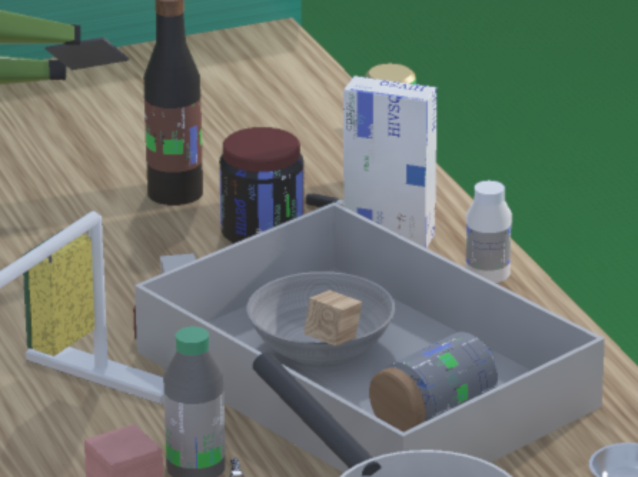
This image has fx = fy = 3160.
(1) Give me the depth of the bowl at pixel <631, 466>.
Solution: In camera coordinates, the bowl at pixel <631, 466> has a depth of 9.5 feet.
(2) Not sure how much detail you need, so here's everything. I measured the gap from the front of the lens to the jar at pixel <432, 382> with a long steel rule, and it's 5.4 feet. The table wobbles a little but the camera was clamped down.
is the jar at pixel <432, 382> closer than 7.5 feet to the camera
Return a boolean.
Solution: true
